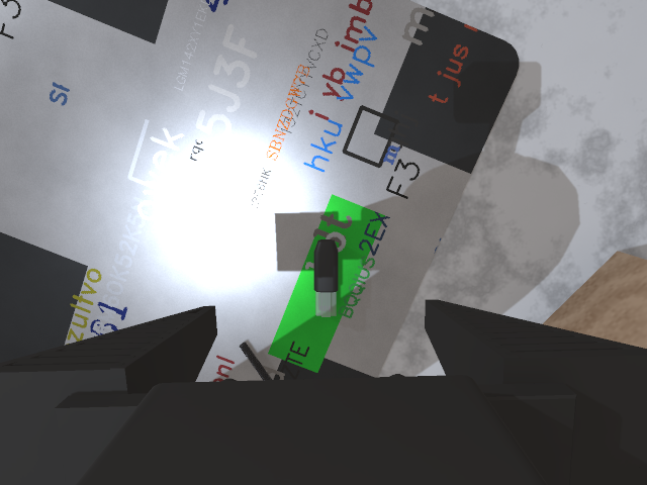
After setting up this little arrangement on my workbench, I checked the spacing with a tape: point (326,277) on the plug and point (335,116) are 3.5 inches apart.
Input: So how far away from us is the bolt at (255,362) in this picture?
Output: 10.1 inches
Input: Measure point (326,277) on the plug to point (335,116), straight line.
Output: 3.5 inches
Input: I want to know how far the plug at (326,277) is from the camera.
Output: 9.4 inches
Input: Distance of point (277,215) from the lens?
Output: 9.6 inches
